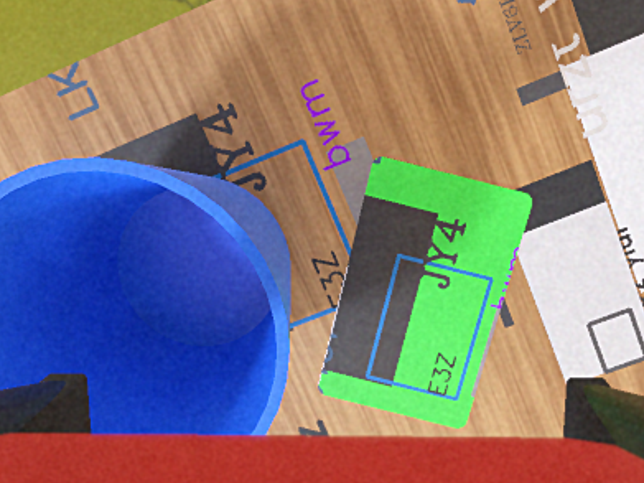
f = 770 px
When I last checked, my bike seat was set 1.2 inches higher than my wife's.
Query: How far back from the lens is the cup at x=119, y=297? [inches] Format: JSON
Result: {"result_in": 10.4}
